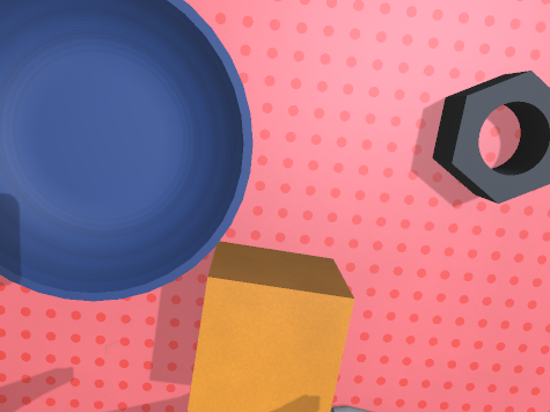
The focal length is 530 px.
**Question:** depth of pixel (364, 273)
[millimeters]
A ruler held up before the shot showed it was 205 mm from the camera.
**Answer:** 205 mm.

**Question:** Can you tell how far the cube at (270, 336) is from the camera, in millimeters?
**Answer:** Approx. 160 mm.

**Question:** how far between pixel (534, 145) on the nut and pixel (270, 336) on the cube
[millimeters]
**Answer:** Approx. 114 mm.

